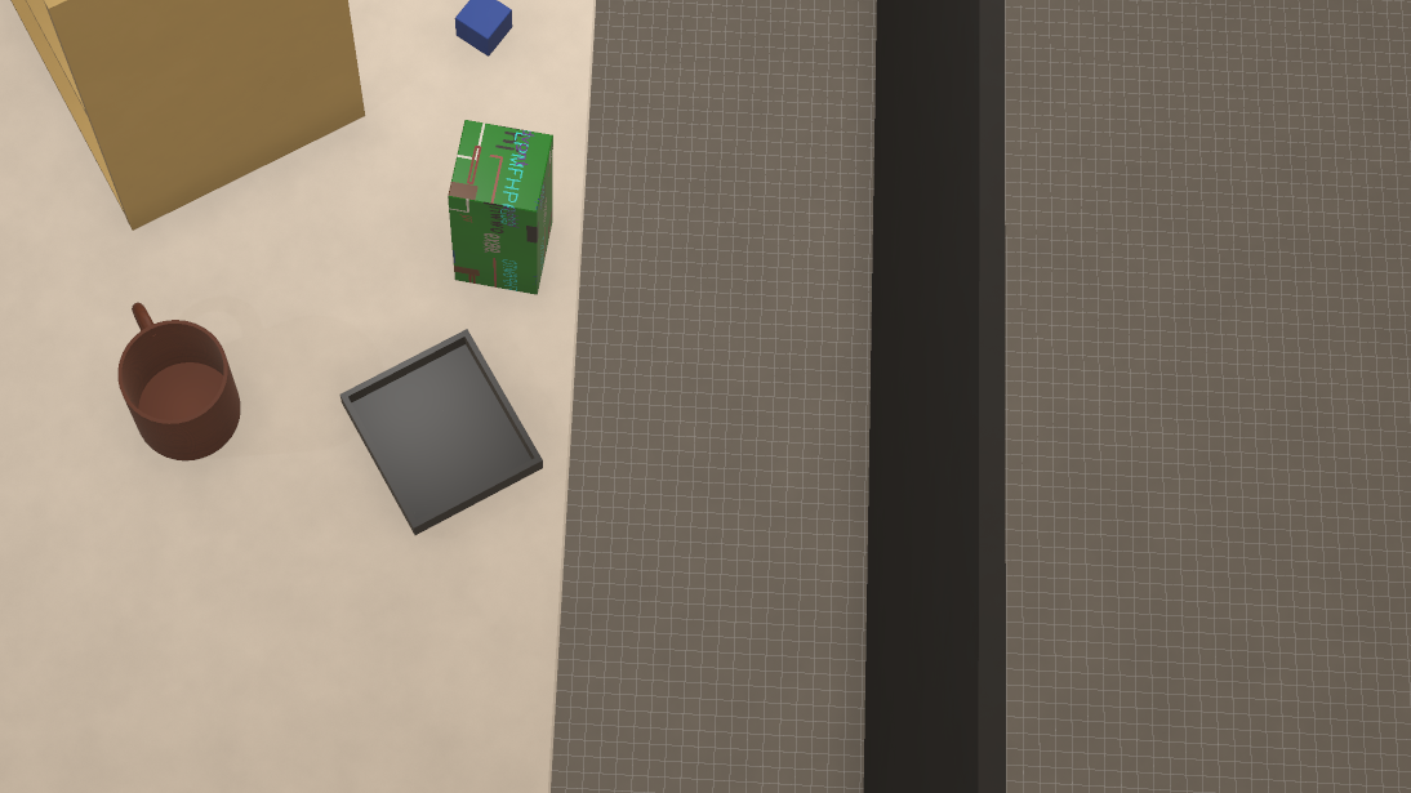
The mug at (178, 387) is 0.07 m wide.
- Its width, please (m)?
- 0.07 m.
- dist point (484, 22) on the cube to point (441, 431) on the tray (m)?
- ~0.28 m.
